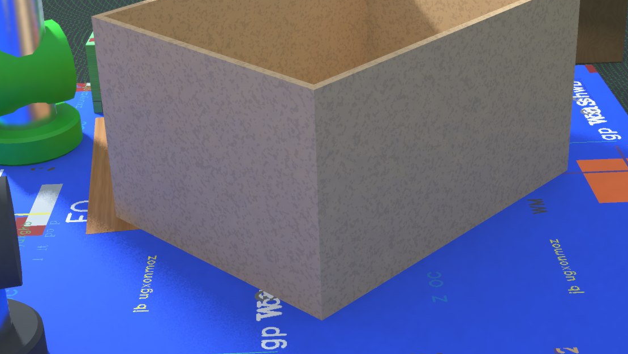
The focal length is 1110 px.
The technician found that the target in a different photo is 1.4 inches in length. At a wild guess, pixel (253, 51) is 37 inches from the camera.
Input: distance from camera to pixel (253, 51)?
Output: 49 inches
